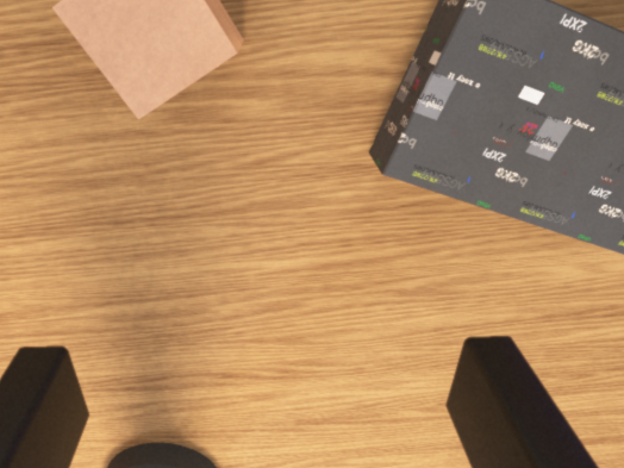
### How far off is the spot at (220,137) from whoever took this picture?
21.6 cm

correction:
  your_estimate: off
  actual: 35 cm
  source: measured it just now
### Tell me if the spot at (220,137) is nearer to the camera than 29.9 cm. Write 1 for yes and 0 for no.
0

